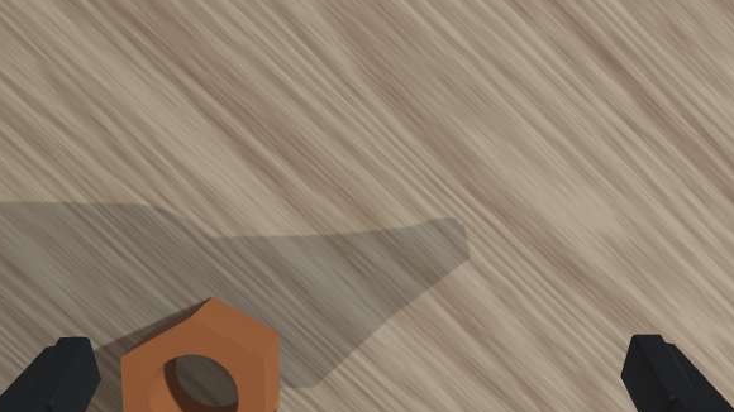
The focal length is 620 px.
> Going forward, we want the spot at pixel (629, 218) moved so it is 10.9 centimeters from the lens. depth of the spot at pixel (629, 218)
about 17.4 centimeters
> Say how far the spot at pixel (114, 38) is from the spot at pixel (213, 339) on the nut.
about 8.9 centimeters
